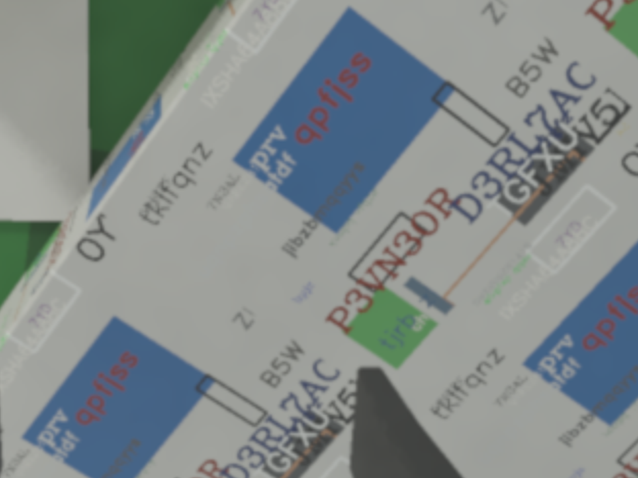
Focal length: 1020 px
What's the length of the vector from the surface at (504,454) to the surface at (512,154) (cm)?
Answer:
6.4 cm
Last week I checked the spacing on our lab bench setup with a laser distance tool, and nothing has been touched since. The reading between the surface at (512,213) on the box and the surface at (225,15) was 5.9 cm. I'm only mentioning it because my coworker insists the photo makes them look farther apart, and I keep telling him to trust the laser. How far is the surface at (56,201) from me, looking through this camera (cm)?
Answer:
19.8 cm
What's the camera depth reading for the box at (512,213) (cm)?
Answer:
18 cm
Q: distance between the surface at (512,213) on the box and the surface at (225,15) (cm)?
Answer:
5.9 cm
